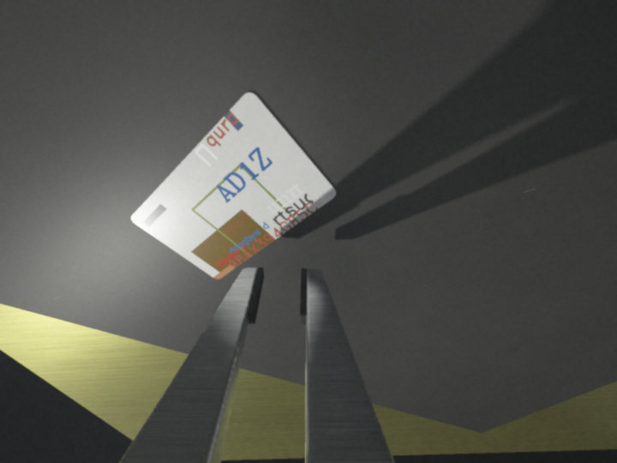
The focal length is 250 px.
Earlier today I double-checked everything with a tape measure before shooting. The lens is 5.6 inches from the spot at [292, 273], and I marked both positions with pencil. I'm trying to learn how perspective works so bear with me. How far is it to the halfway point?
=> 2.8 inches
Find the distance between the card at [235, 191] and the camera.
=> 4.4 inches
